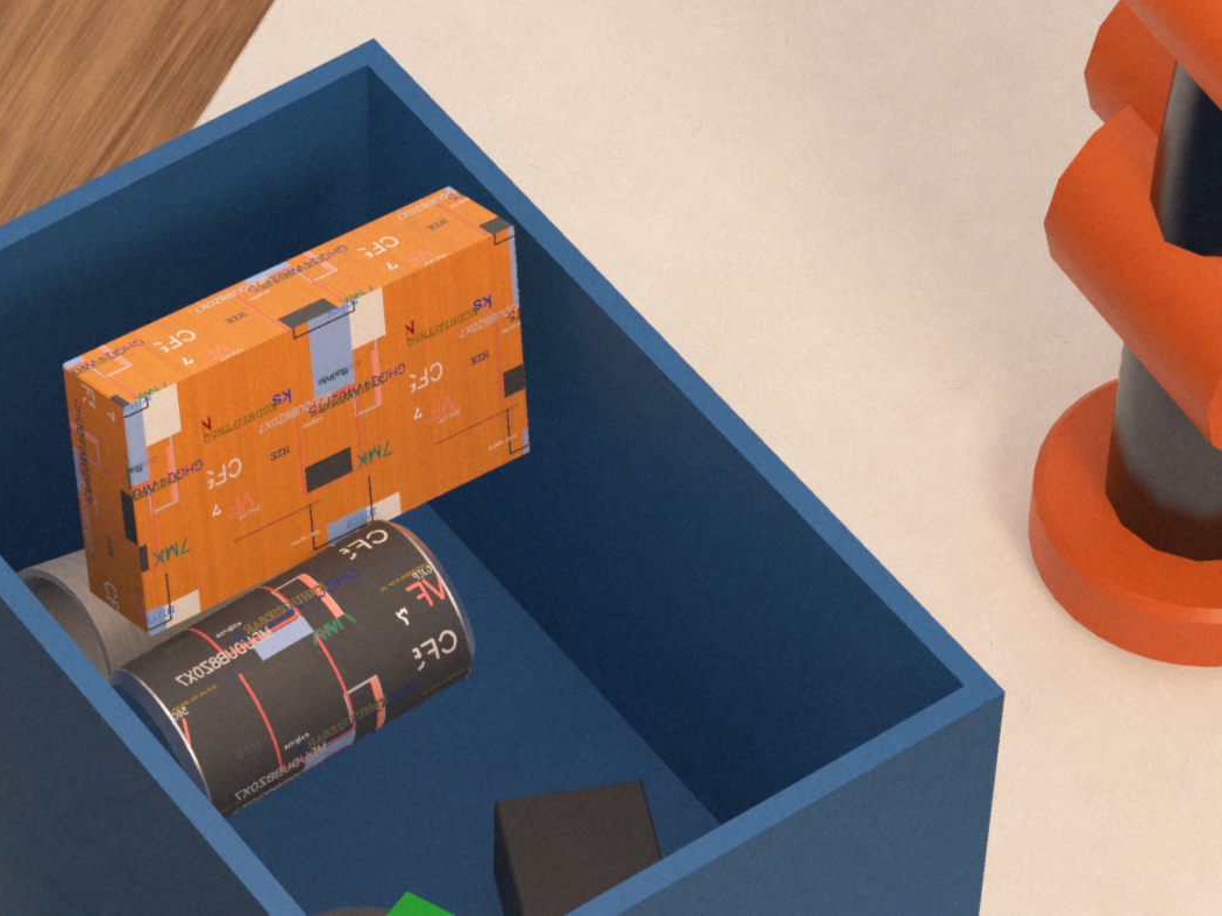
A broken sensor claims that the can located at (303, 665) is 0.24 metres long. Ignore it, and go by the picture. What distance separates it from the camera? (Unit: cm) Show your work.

True size ≈ 12.2 cm
Edge pixels: (164, 747), (449, 580)
Size in the image = √((449 − 164)² + (747 − 580)²) = 330 px
Focal length ≈ 6310 px
Distance from the camera = focal length × true size / size in the image = 6310 × 12.2 / 330 = 233.3 cm
